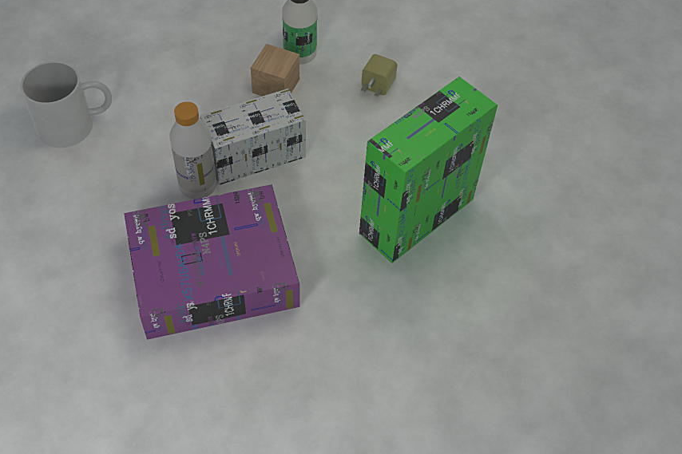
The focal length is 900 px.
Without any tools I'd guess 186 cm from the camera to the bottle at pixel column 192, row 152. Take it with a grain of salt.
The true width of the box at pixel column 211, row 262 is 19 cm.
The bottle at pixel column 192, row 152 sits 115 cm from the camera.
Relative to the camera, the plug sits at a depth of 131 cm.
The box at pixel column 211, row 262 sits 110 cm from the camera.
